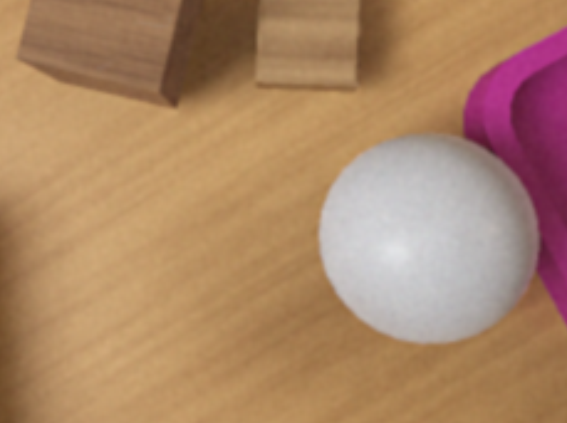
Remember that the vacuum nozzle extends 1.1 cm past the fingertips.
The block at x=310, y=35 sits 15.3 cm from the camera.
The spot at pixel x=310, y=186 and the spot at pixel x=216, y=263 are 2.9 cm apart.
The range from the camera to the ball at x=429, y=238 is 12.5 cm.
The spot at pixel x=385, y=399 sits 16.9 cm from the camera.
